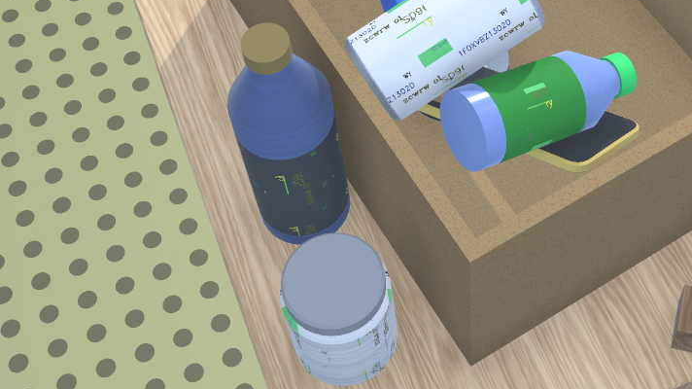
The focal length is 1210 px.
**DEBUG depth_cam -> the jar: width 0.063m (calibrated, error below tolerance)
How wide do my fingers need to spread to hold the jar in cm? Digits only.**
6.3

